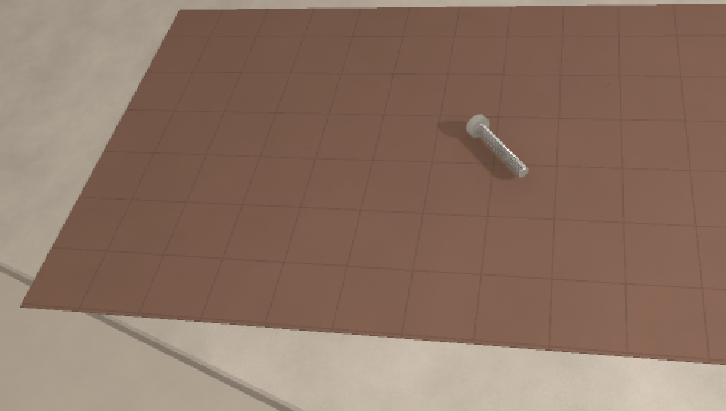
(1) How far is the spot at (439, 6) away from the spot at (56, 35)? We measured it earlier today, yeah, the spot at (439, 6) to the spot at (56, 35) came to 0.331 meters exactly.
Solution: 0.331 meters
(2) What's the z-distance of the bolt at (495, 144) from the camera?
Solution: around 0.415 meters
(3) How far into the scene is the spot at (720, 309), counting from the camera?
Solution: around 0.333 meters
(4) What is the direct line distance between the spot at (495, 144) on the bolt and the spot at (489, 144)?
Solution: around 0.004 meters
